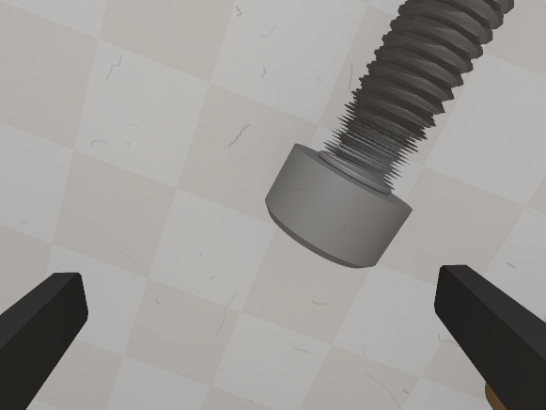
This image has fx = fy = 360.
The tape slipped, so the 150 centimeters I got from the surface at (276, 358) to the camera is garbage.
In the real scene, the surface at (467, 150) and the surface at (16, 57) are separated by 12.4 centimeters, point to point.
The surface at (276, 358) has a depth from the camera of 11.8 centimeters.
